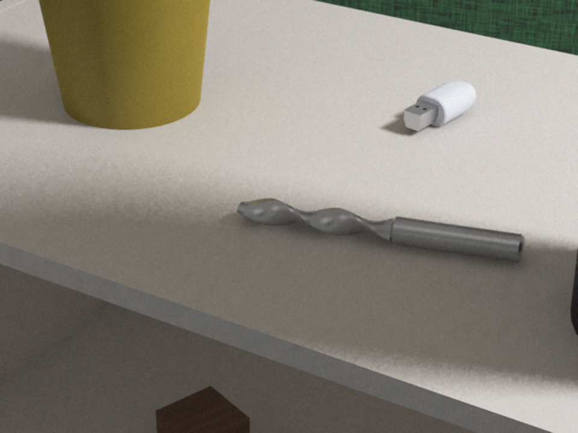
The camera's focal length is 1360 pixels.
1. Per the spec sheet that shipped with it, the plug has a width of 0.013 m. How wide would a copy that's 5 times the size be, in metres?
It works out to 0.065 m.
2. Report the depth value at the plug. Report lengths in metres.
The camera is 0.492 m from the plug.
